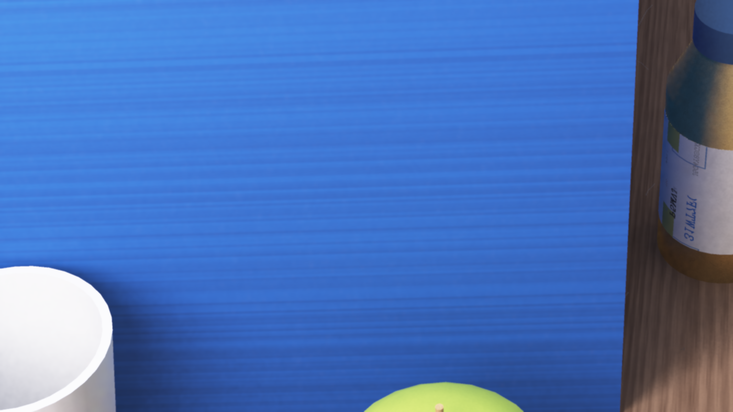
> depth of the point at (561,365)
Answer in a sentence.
Seen from the camera, the point at (561,365) lies at a depth of 64 centimetres.
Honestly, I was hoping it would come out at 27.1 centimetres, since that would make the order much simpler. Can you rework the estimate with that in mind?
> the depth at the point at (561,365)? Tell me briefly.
The camera depth at the point at (561,365) is 64 centimetres.
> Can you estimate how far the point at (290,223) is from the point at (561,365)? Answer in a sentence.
In the real scene, the point at (561,365) and the point at (290,223) are separated by 11.1 centimetres, point to point.
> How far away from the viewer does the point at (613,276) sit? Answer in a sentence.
The camera sees the point at (613,276) at a depth of 61.1 centimetres.
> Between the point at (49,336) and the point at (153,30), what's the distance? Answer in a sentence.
Measured point to point, the point at (49,336) and the point at (153,30) are 12.8 centimetres apart.
